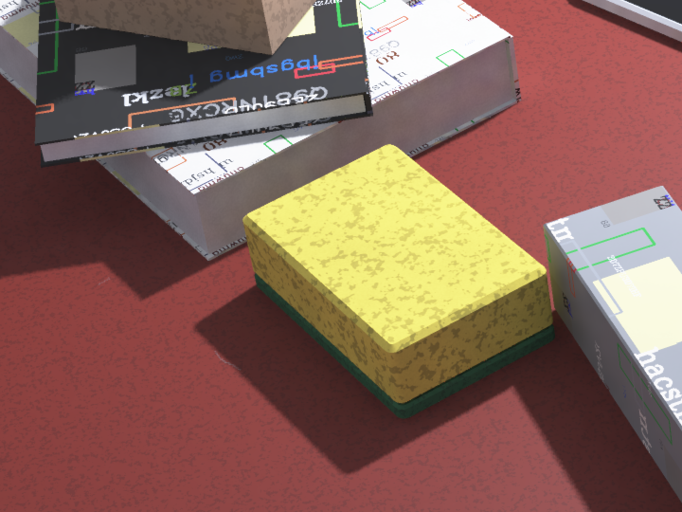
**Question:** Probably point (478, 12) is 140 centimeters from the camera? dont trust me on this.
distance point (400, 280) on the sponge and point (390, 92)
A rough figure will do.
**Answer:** 11 centimeters

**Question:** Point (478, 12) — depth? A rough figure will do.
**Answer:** 115 centimeters

